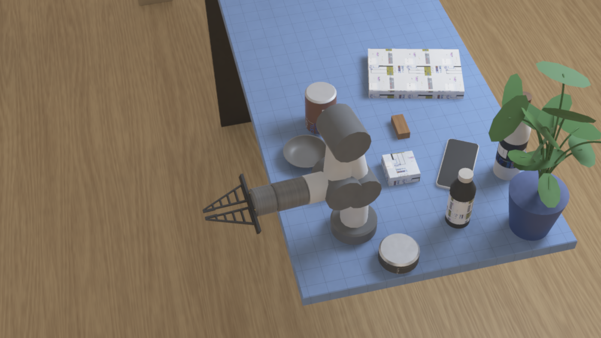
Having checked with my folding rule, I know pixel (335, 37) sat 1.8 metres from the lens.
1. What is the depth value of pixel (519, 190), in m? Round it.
The camera is 1.4 metres from pixel (519, 190).
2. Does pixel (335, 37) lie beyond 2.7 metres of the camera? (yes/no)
no
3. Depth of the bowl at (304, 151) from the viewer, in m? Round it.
1.6 metres.
